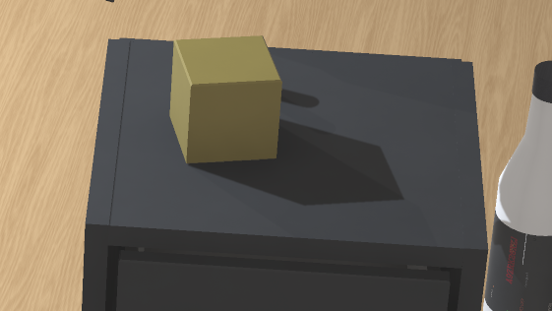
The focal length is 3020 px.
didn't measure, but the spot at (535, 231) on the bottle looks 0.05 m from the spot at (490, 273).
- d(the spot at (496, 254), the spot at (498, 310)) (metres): 0.04
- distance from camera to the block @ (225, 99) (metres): 1.81
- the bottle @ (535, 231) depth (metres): 2.13
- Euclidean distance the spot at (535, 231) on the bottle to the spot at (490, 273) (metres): 0.06
